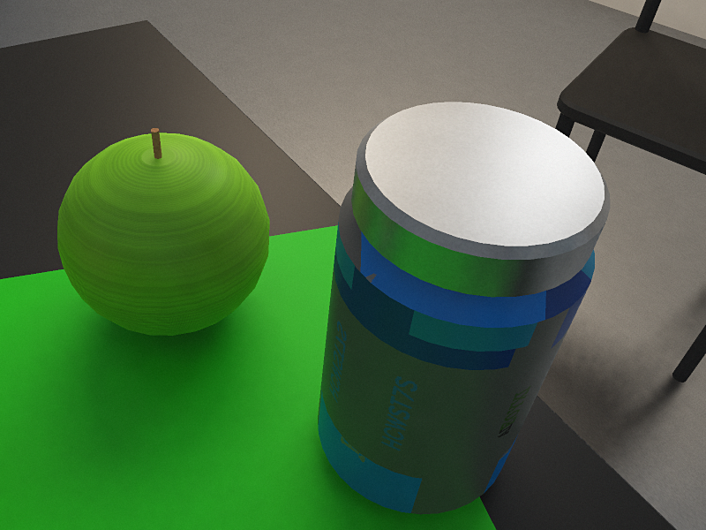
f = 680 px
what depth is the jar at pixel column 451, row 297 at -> 150 mm.
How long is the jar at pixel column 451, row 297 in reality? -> 121 mm.
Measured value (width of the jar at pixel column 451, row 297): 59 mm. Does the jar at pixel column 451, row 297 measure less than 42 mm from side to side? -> No.
